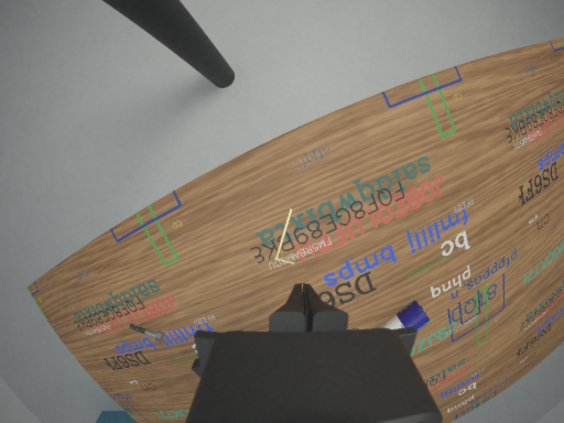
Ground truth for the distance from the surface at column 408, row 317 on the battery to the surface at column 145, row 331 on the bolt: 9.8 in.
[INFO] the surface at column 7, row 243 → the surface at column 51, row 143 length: 28.1 in
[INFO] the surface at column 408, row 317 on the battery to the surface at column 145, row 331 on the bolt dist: 9.8 in
